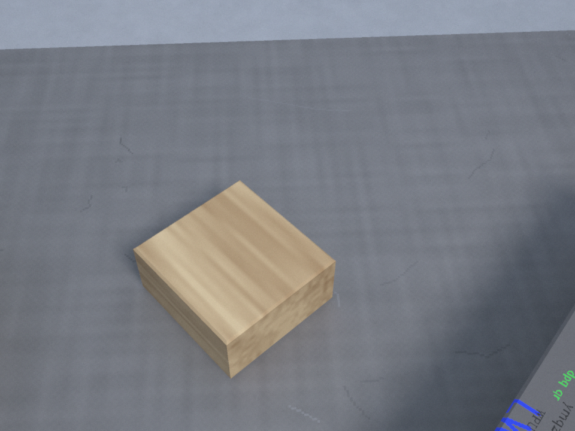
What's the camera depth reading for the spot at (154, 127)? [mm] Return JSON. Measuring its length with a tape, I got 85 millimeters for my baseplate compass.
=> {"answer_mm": 263}
